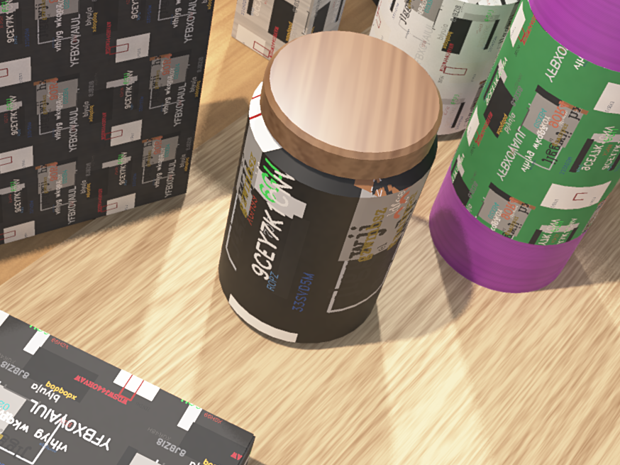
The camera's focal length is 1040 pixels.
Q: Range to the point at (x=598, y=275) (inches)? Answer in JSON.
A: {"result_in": 21.6}
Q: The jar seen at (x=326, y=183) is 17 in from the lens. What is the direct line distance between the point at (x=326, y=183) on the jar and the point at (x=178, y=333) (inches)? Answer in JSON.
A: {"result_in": 5.2}
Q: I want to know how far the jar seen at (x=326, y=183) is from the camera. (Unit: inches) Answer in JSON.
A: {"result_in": 17}
